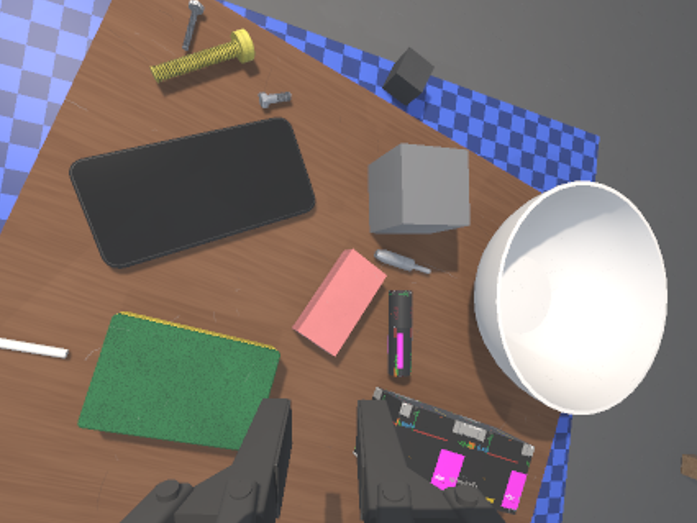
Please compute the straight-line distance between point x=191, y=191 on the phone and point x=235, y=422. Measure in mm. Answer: About 151 mm
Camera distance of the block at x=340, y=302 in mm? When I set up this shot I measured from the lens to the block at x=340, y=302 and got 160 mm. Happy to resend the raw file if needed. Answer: 160 mm
